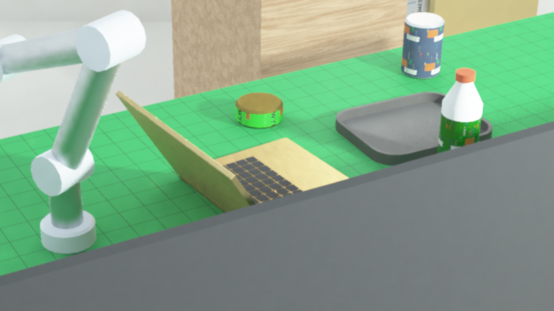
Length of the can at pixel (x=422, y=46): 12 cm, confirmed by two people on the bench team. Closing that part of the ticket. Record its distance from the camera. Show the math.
Real size ≈ 12.0 cm (given)
Edge pixels: (420, 79), (425, 13)
Size in pixels = √((425 - 420)² + (79 - 13)²) = 66 px
Focal length ≈ 1160 px
Depth = focal length × real size / size in pixels = 1160 × 12.0 / 66 = 210.9 cm
